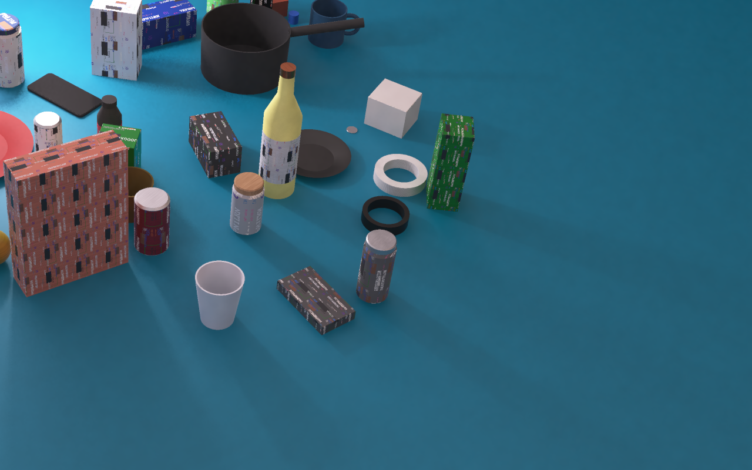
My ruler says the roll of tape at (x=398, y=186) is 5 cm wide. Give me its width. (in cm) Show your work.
Physical size ≈ 5.0 cm, as given
Answer: 5.0 cm
